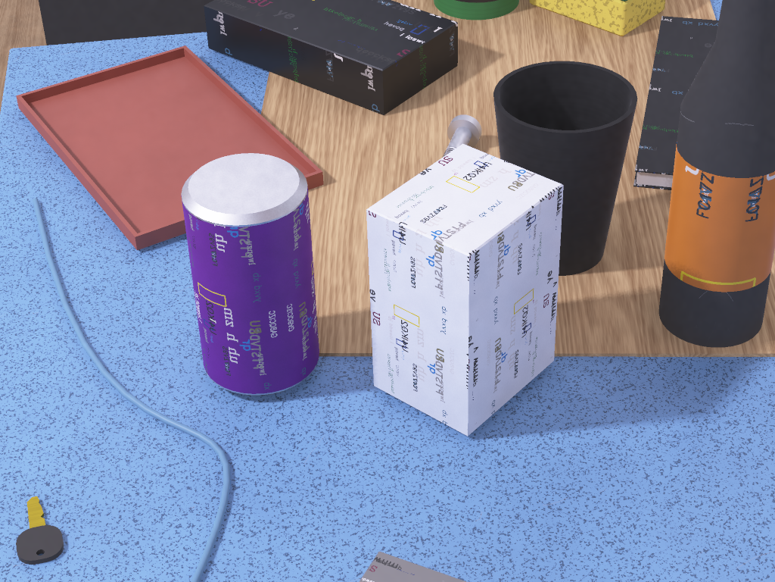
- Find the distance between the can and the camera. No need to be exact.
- 77 cm
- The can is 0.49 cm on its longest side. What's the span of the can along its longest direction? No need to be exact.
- That 0.49 cm doesn't fit this picture. I'd estimate 13 cm.
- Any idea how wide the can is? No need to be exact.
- 6 cm
